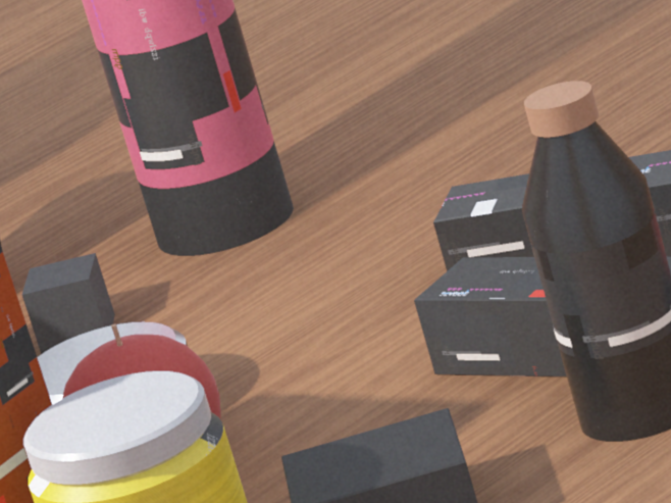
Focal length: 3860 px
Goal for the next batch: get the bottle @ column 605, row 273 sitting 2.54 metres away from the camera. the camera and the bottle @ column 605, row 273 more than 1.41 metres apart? Yes.
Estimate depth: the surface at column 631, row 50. 2.17 metres.
